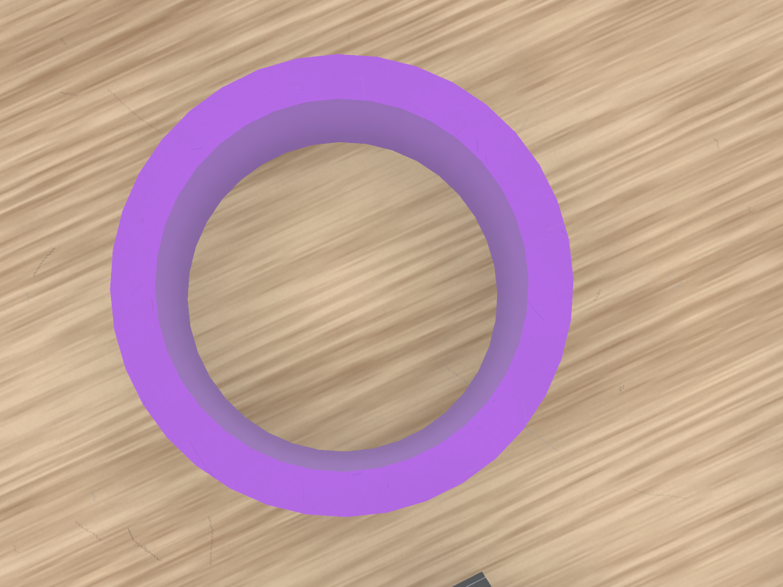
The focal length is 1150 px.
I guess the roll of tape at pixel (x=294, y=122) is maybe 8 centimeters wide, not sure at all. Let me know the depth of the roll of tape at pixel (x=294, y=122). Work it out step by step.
Actual size ≈ 9.4 cm
Edges: (135, 388), (548, 182)
Apparent size = √((548 - 135)² + (388 - 182)²) = 462 px
Distance = focal length × actual size / apparent size = 1150 × 9.4 / 462 = 23.4 cm
